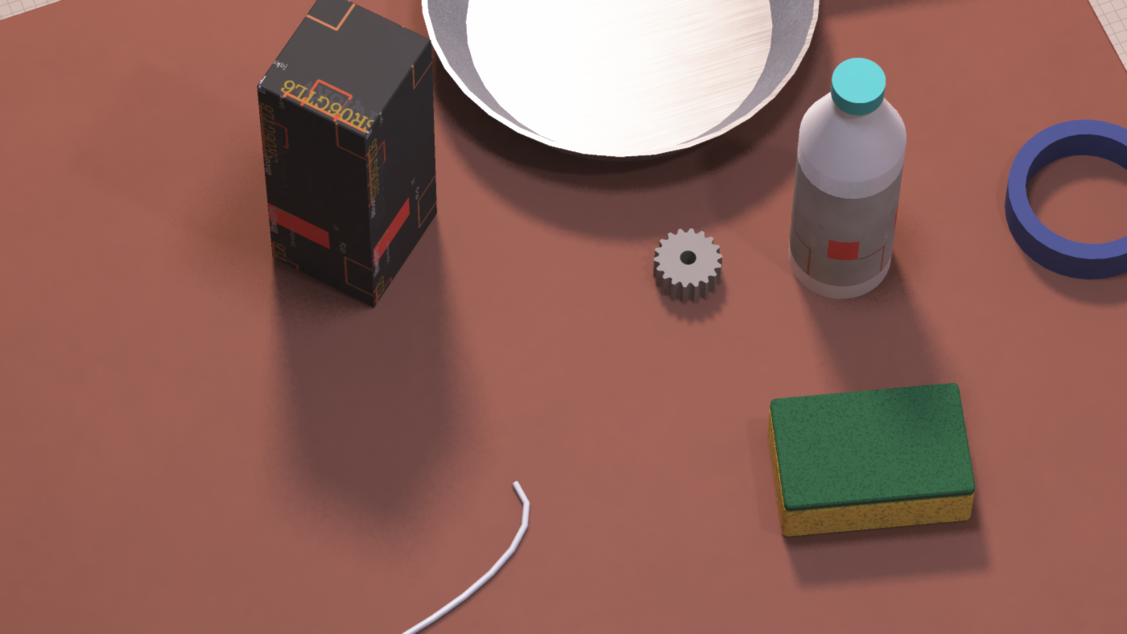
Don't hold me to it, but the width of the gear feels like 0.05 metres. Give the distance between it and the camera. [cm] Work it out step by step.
Actual size ≈ 3.9 cm
Edges: (653, 264), (720, 267)
Apparent size = √((720 - 653)² + (267 - 264)²) = 67 px
Focal length ≈ 4850 px
Depth = focal length · actual size / apparent size = 4850 · 3.9 / 67 = 282.3 cm
